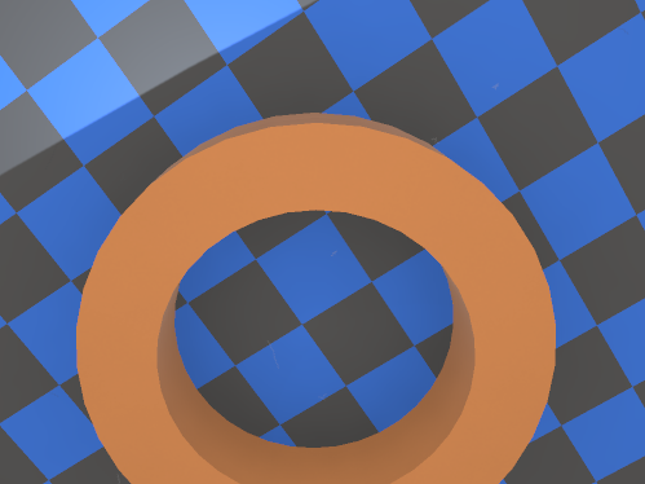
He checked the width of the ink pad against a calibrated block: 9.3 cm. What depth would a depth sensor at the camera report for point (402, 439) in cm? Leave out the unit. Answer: 18.5
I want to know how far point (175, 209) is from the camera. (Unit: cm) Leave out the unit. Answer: 15.1
